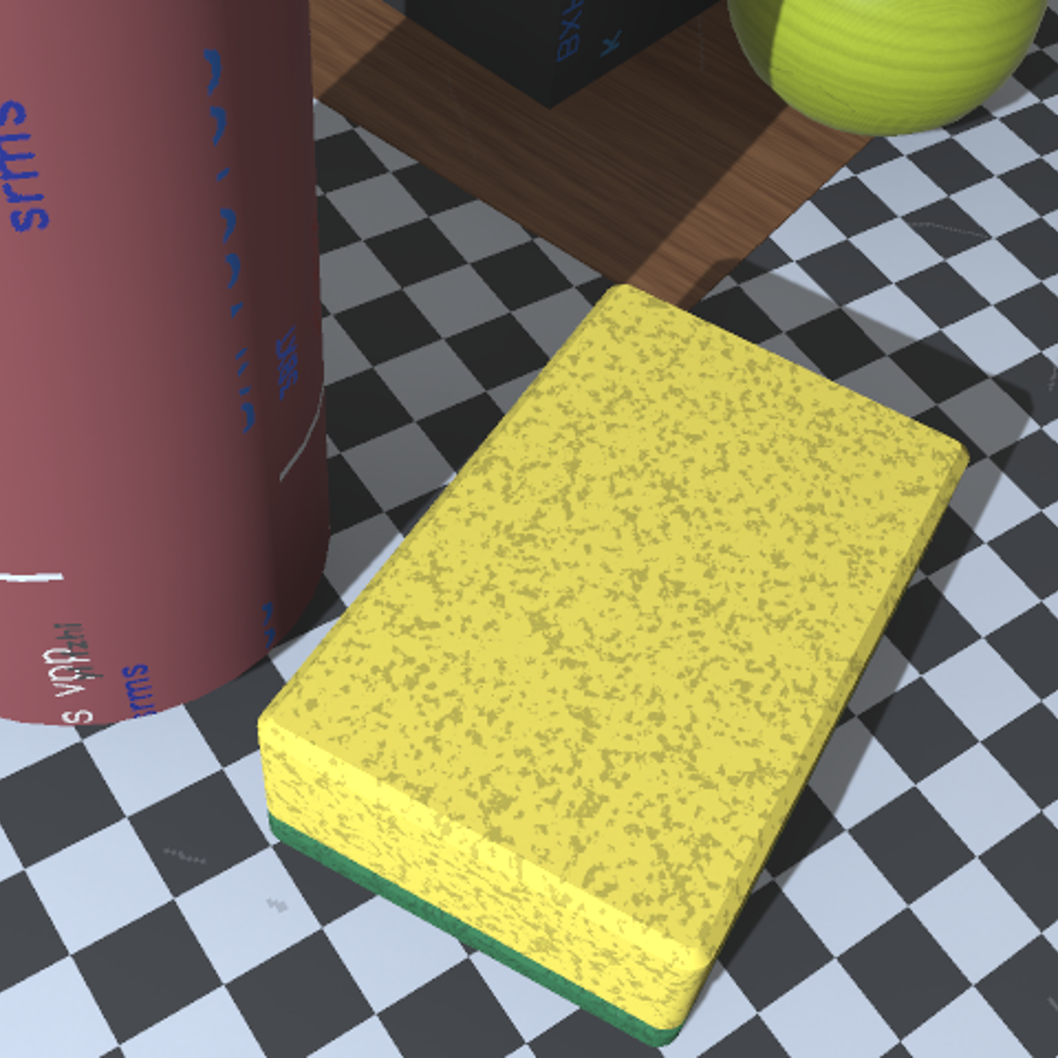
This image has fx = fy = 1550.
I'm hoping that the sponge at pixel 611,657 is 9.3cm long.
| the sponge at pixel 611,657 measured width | 6.6cm |
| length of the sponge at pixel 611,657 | 10.5cm |
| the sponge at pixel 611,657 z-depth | 21.6cm |
